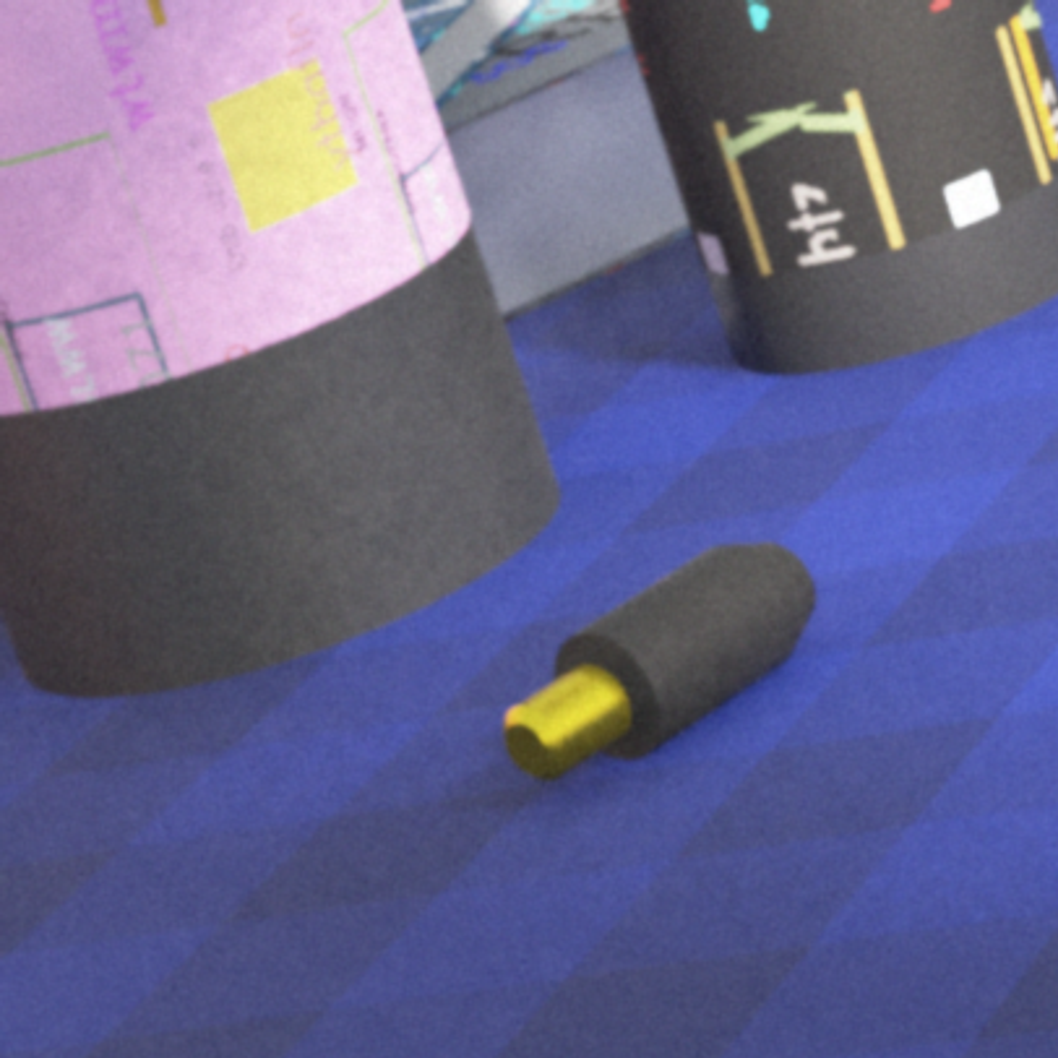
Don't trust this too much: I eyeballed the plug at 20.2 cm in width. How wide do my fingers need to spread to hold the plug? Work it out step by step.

Distance from the camera ≈ 67.4 cm
Edges: (621, 606), (698, 721)
Span in pixels = sqrt((698 - 621)^2 + (721 - 606)^2) = 138 px
Focal length ≈ 5900 px
Actual span = distance from the camera * span in pixels / focal length = 67.4 * 138 / 5900 = 1.6 cm
